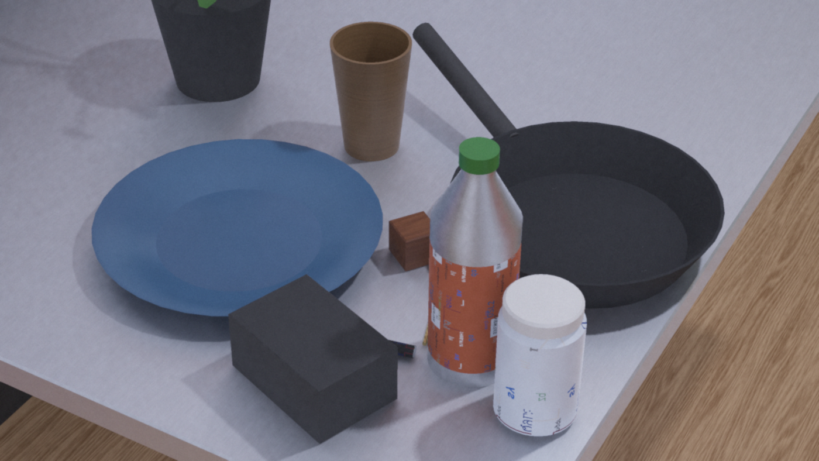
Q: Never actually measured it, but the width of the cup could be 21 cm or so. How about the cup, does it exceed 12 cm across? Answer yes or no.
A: no
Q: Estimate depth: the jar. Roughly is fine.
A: ~114 cm
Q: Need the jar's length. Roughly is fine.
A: ~12 cm
